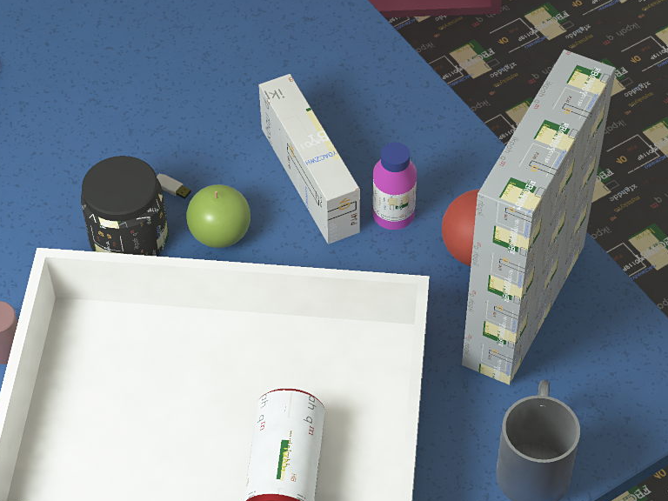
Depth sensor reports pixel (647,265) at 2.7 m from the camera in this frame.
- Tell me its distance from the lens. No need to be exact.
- 2.7 m.
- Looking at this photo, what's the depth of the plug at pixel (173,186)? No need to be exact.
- 1.8 m.
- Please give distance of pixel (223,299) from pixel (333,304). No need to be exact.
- 0.1 m.
